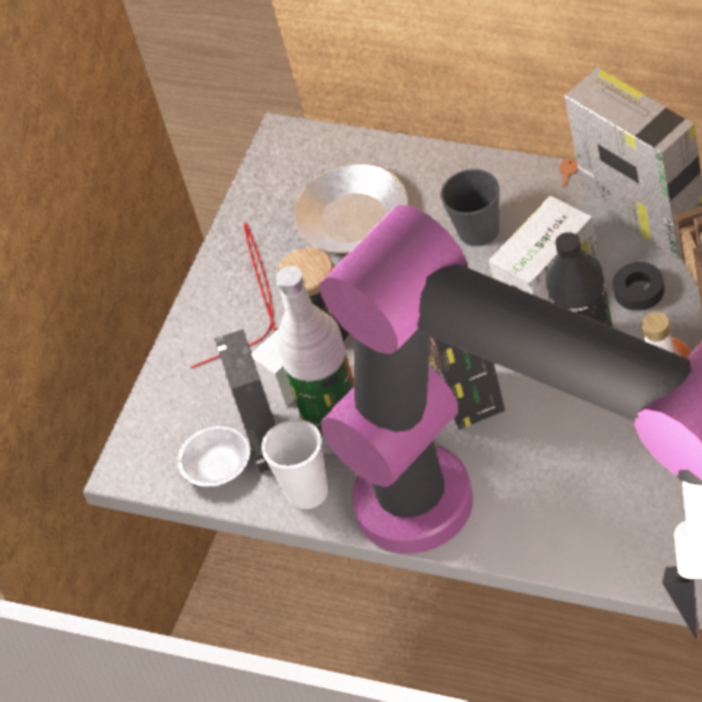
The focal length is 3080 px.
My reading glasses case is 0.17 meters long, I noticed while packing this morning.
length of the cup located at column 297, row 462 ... 0.11 meters
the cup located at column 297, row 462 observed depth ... 3.73 meters
